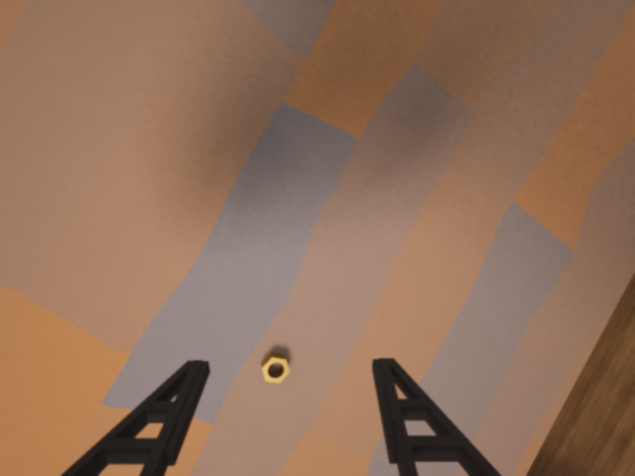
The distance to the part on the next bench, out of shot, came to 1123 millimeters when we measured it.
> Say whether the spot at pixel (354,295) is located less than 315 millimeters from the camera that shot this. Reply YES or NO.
YES
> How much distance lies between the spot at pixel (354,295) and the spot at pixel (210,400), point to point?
Around 93 millimeters
